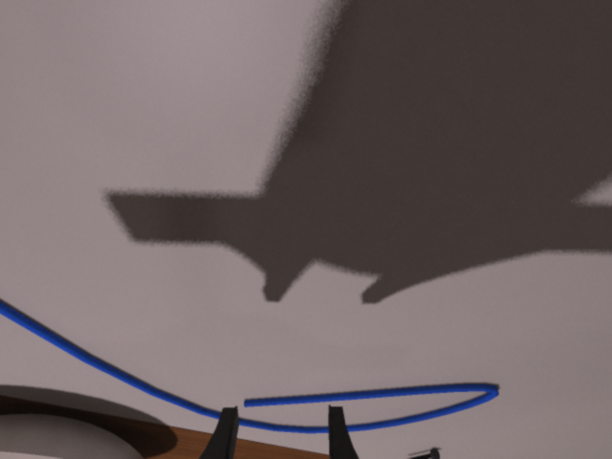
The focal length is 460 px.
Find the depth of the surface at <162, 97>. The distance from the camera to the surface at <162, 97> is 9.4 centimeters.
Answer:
It's 9.4 centimeters.
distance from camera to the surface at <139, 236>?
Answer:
12.9 centimeters.
